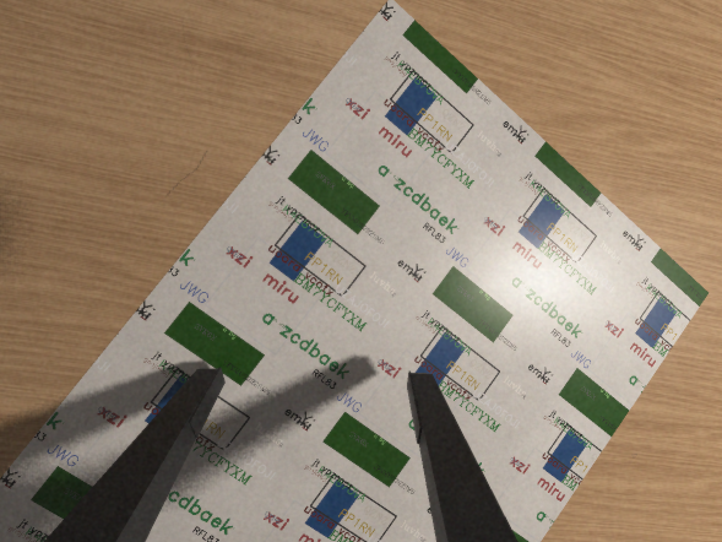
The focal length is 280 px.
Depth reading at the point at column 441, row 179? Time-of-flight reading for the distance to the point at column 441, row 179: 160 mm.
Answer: 160 mm.
